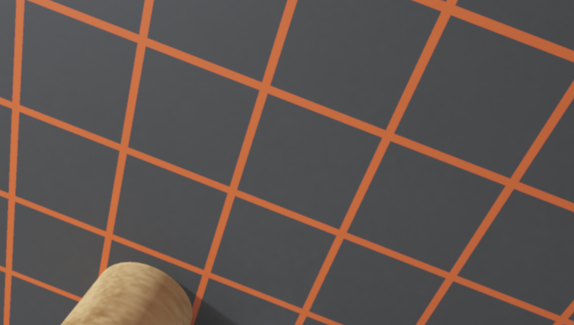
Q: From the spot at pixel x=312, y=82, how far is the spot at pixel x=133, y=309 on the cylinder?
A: 10.6 cm.
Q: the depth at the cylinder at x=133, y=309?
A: 19 cm.
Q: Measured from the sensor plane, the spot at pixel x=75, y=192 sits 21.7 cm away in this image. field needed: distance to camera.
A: 21.7 cm.
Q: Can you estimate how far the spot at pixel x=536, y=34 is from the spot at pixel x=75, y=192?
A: 18.2 cm.
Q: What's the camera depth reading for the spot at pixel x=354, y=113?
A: 17.5 cm.
